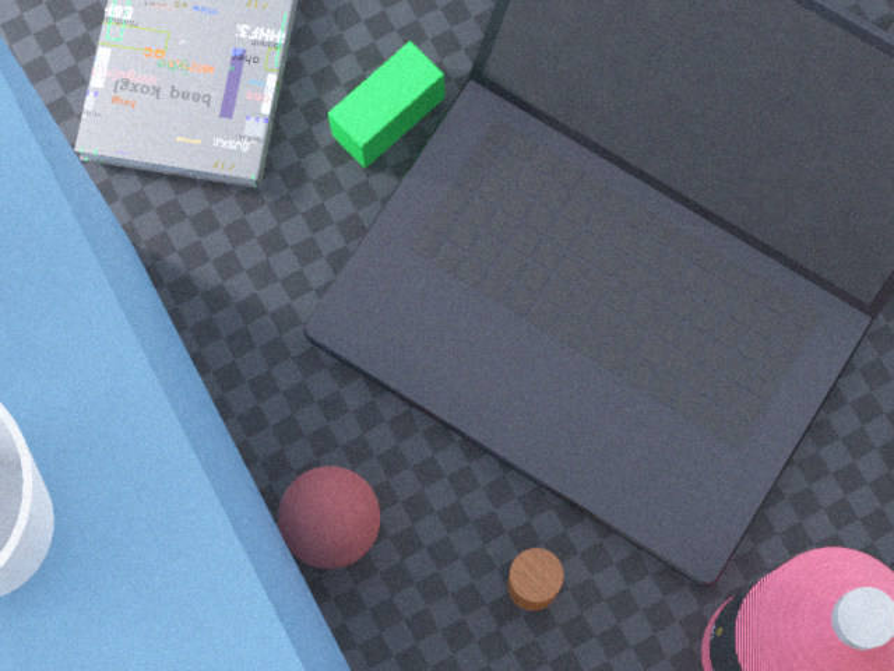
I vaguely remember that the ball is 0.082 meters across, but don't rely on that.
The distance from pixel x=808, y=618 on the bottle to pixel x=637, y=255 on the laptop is 0.377 meters.
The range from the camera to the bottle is 0.965 meters.
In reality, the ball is 0.065 meters wide.
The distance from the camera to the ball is 1.186 meters.
